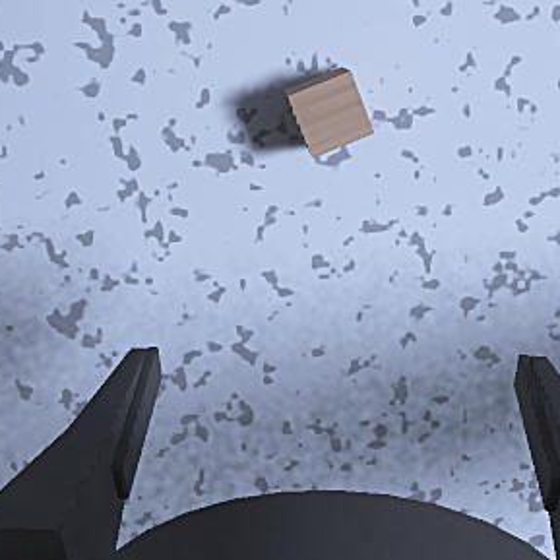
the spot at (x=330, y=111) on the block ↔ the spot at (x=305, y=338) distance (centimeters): 7.9
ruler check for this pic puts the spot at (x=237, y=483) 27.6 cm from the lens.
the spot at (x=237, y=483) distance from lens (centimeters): 27.6
